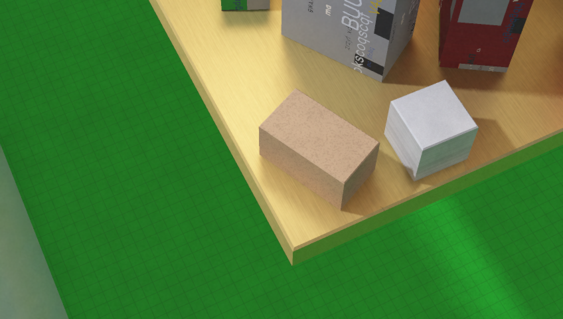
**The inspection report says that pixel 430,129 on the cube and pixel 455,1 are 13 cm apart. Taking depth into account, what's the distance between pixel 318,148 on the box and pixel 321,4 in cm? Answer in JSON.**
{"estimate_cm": 15.6}

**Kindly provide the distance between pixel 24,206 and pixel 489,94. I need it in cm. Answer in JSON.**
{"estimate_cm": 138.4}

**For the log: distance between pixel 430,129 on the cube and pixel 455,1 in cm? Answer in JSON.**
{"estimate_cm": 13}

